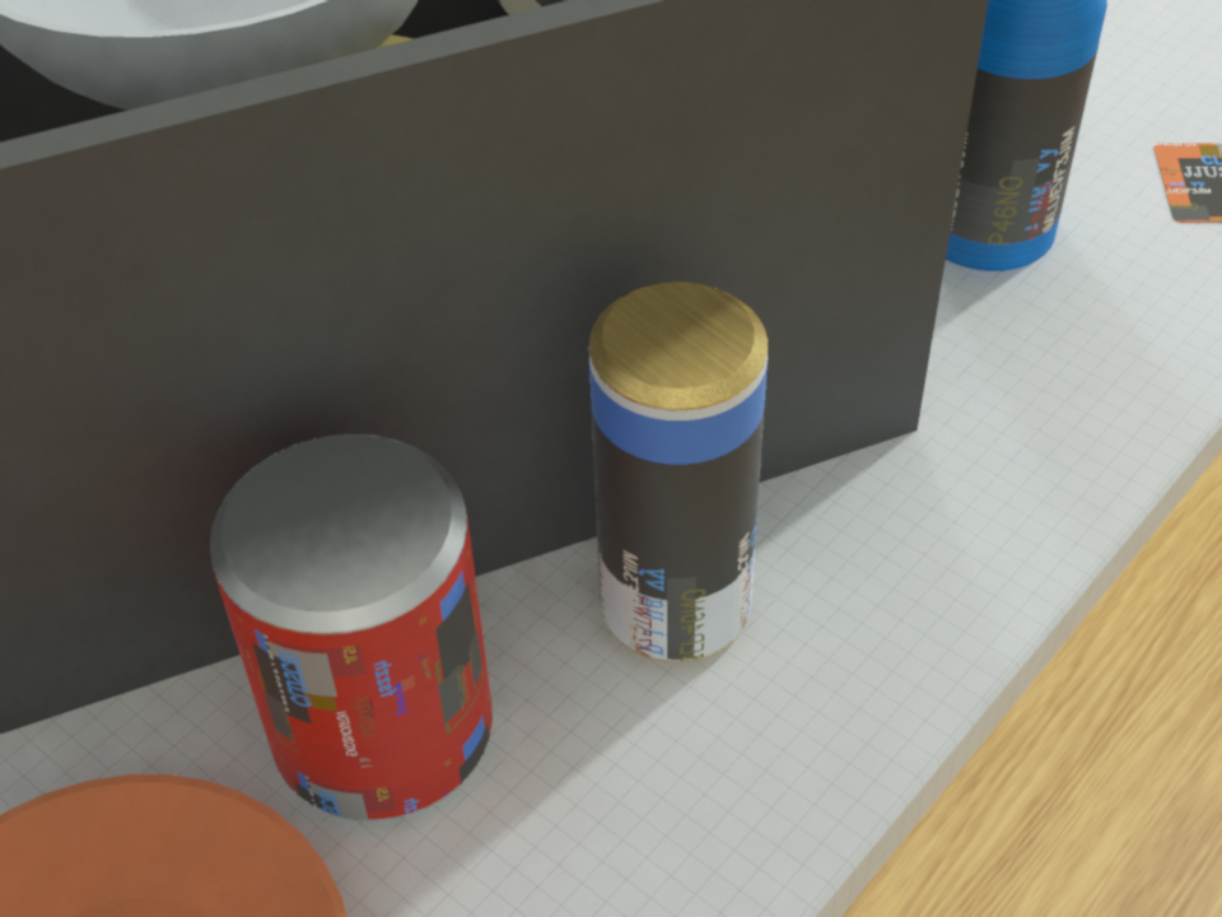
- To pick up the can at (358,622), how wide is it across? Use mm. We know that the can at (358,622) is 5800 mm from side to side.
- That 5800 mm doesn't fit this picture. I'd estimate 71 mm.
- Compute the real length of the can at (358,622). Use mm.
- around 125 mm
